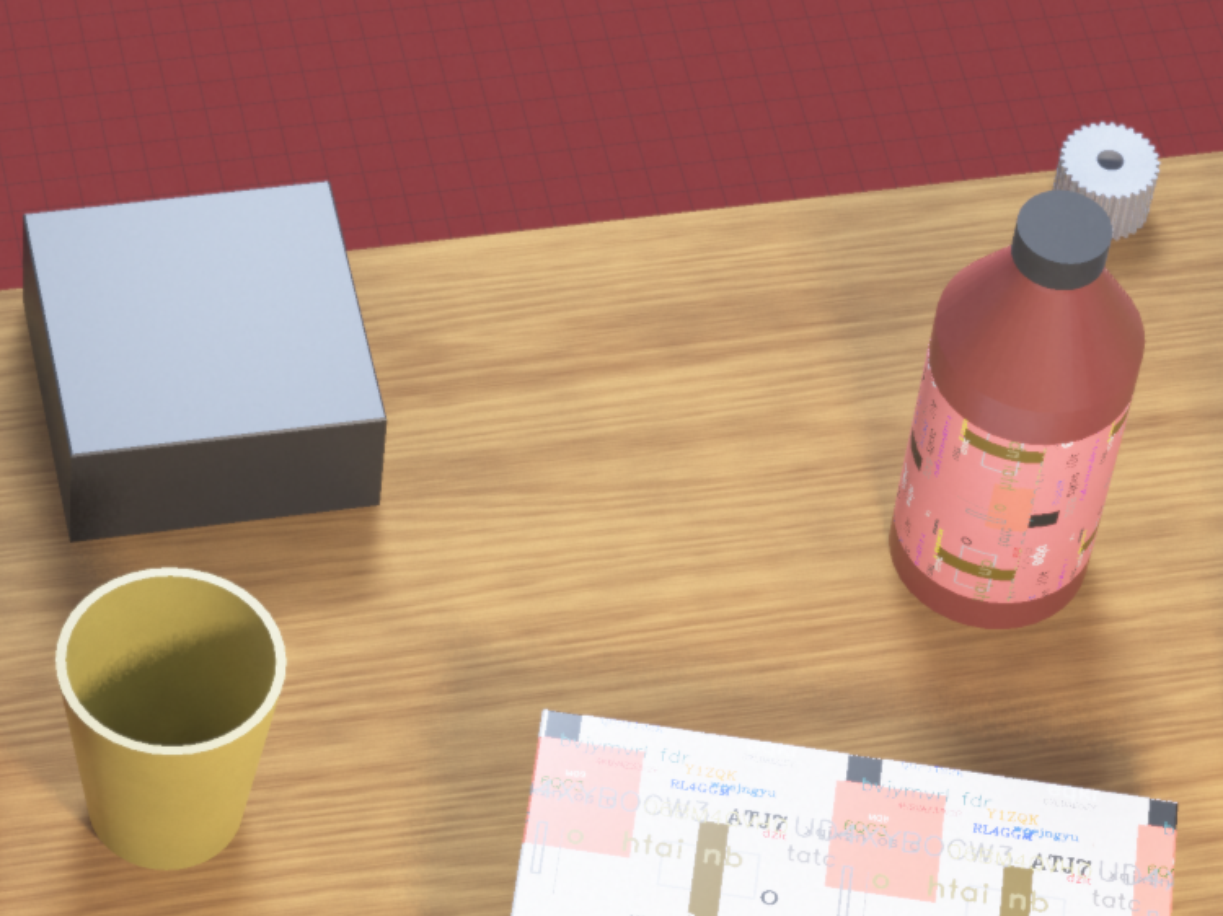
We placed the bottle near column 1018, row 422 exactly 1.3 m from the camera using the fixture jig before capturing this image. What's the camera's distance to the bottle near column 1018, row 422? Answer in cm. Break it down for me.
Depth ≈ 130.0 cm (your figure)
So the depth is 130.0 cm.
